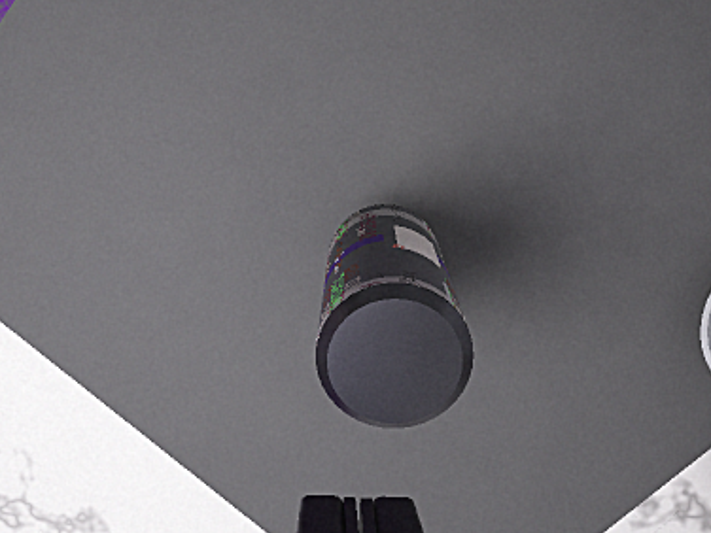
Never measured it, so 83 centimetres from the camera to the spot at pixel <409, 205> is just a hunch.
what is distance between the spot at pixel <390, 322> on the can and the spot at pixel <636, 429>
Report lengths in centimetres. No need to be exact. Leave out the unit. 22
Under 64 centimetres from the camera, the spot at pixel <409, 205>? yes
